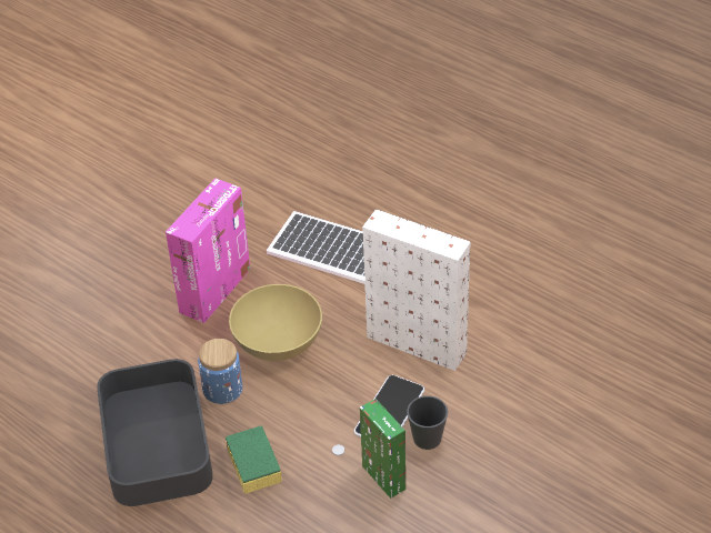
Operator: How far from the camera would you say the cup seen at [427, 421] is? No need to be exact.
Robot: 2.8m
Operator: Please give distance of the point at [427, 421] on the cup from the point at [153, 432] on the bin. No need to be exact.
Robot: 0.5m
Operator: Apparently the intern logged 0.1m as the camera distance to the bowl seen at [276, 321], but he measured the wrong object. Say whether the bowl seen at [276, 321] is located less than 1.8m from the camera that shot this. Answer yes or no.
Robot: no
